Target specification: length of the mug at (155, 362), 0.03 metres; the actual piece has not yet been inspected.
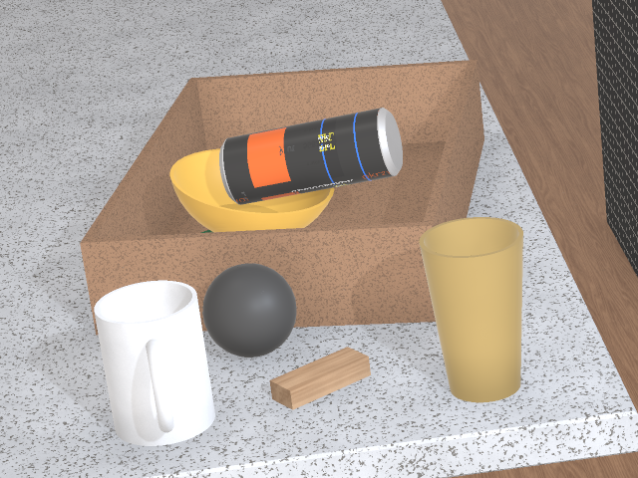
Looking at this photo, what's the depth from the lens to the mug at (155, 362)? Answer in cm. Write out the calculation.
Physical size ≈ 11.1 cm
Edges: (141, 282), (170, 443)
Size in the image = √((170 - 141)² + (443 - 282)²) = 164 px
Focal length ≈ 2010 px
Depth = focal length × physical size / size in the image = 2010 × 11.1 / 164 = 136.0 cm
